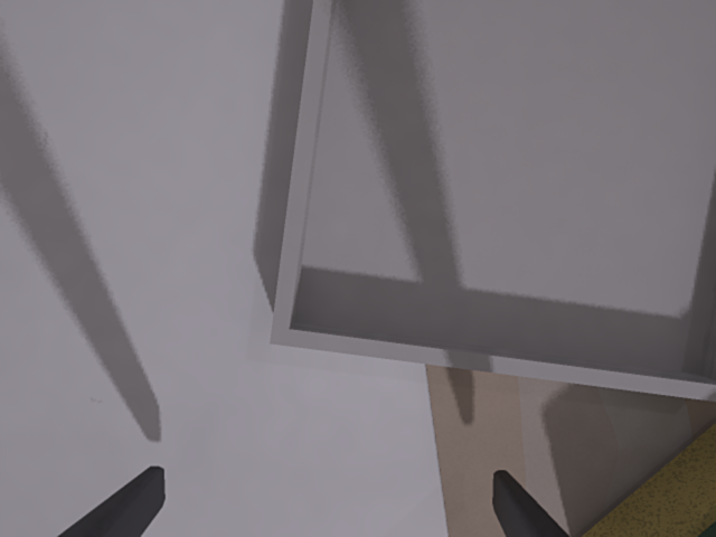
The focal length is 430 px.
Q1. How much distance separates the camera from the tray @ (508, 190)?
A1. ~115 mm

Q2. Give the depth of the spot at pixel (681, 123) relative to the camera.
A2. ~115 mm

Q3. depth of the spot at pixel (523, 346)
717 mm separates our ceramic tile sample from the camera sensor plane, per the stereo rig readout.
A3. ~118 mm

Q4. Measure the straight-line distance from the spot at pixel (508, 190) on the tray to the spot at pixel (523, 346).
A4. ~43 mm

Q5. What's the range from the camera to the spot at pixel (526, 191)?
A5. ~115 mm

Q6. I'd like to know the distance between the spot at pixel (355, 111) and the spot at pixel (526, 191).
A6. ~51 mm

